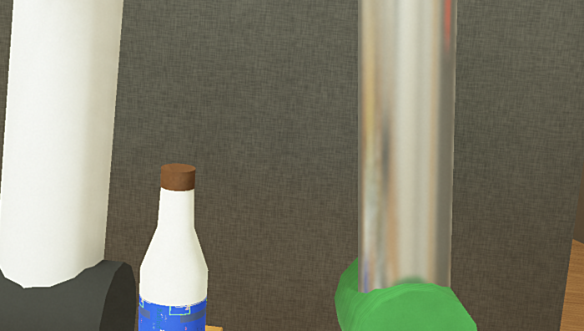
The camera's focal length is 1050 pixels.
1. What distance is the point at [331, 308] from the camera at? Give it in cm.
~144.9cm
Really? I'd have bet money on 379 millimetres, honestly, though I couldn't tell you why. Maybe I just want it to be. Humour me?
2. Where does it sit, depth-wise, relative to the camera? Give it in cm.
~144.9cm
